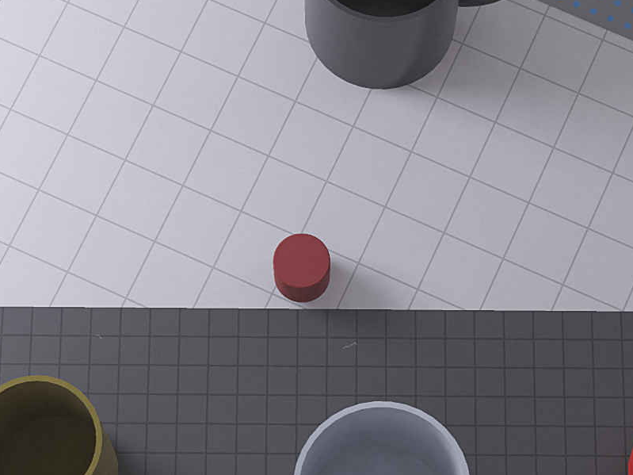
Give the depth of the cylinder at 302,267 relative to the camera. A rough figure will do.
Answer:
116 centimetres.
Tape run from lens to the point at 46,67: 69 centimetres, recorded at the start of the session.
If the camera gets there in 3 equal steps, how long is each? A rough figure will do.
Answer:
23 centimetres.
